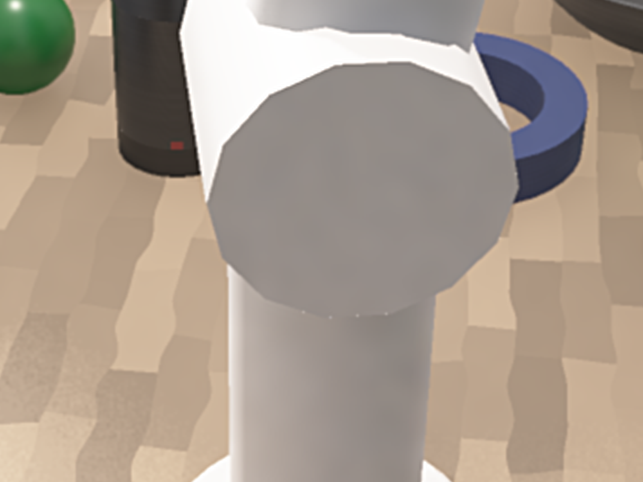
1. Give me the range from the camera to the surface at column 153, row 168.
77.7 centimeters
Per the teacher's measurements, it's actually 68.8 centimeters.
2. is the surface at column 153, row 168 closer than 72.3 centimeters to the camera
Yes
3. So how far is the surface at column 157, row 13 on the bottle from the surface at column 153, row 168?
6.9 centimeters
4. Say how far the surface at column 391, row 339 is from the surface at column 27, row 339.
21.8 centimeters
